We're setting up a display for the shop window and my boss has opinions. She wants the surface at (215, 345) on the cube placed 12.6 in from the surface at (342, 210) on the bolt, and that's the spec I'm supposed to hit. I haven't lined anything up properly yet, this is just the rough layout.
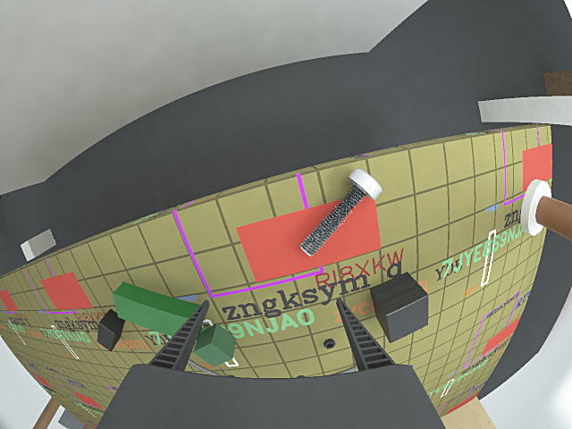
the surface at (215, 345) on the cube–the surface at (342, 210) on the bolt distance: 7.6 in.
